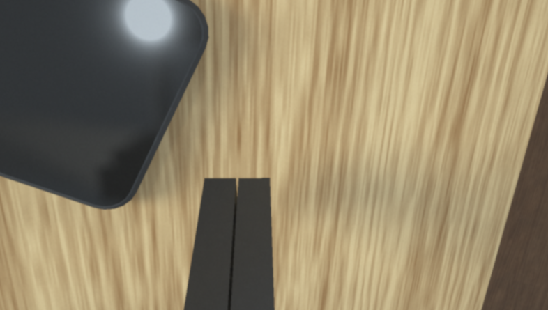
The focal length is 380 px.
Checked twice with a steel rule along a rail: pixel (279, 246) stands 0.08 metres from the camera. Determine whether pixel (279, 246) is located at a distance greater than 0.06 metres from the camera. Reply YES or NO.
YES.
